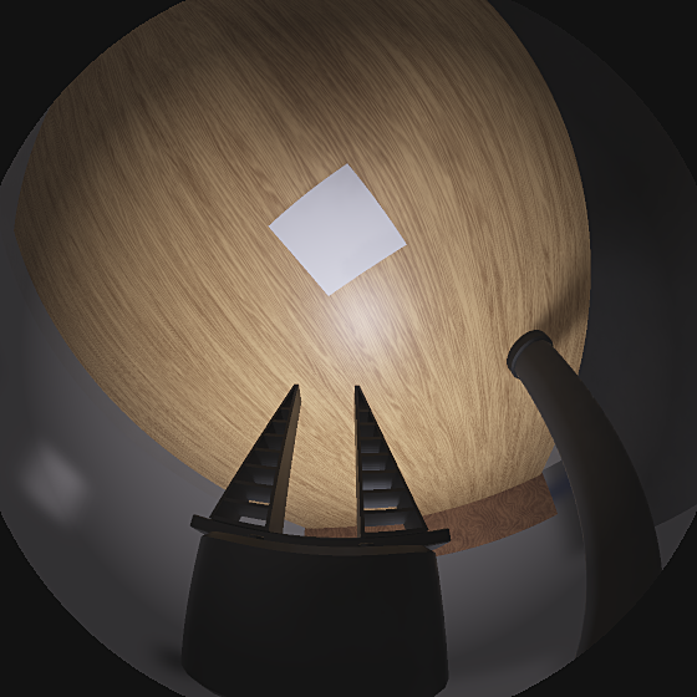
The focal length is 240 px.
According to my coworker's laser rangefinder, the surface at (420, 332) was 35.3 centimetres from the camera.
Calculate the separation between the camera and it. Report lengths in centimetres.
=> It's 35.3 centimetres.
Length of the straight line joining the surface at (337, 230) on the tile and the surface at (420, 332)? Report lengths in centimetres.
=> It comes to 19.1 centimetres.
